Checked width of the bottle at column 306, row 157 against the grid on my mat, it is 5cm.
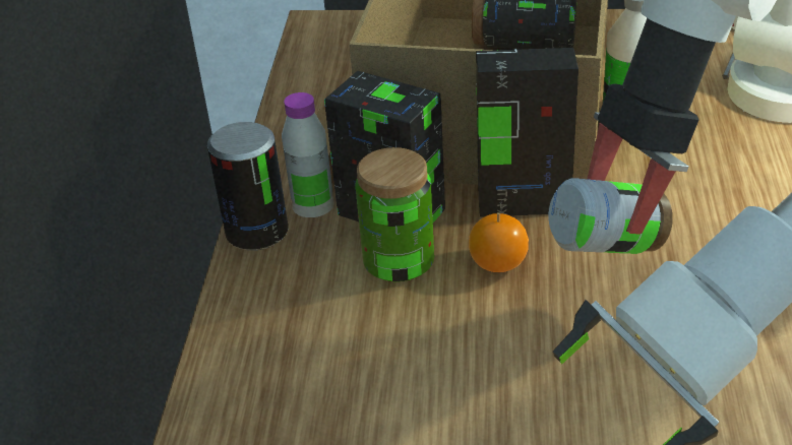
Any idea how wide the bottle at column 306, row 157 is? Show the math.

True size ≈ 5.0 cm (as stated)
There's nothing to calculate: the width is 5.0 cm.
